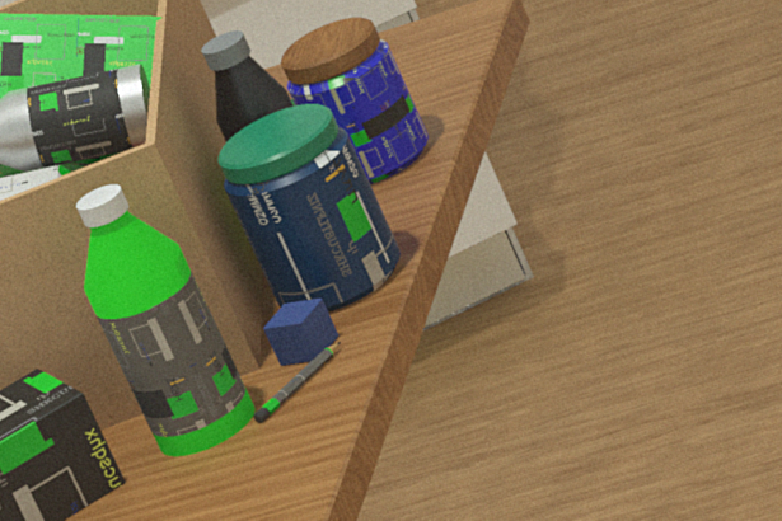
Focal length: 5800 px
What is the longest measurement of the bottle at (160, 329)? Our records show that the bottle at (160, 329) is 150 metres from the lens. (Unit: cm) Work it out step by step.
150 metres can't be right, so I'll go by the picture.
Distance: about 363.0 cm
Opposite edges: (95, 189), (214, 445)
Span in the image = sqrt((214 - 95)^2 + (445 - 189)^2) = 282 px
Physical span = distance * span in the image / focal length = 363.0 * 282 / 5800 = 17.6 cm
